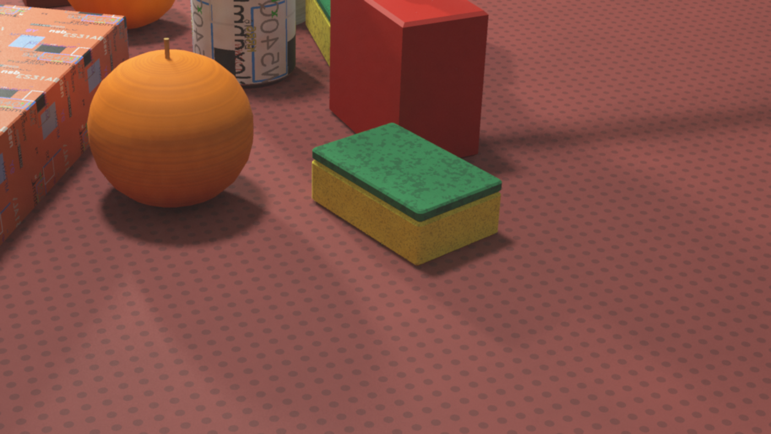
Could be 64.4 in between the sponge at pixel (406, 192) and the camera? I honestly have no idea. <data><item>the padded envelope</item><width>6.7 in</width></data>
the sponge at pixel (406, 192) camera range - 23.4 in
